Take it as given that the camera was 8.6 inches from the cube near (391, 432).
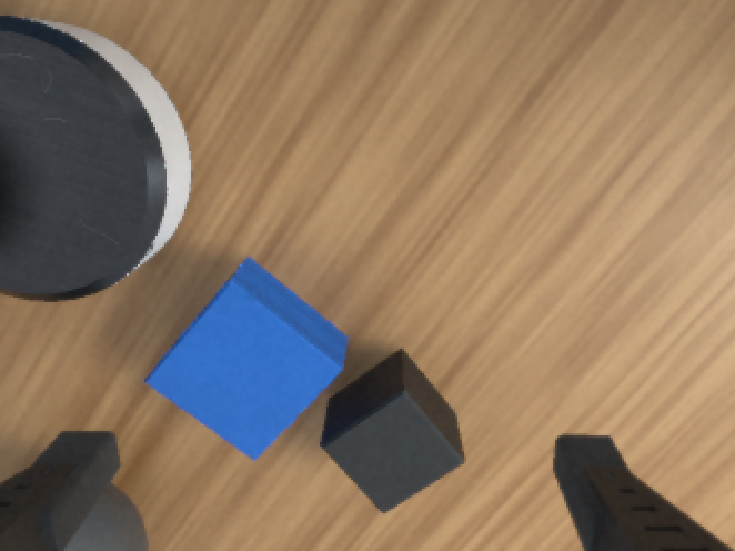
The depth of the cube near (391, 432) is 8.6 inches.
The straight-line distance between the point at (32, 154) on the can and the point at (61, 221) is 0.8 inches.
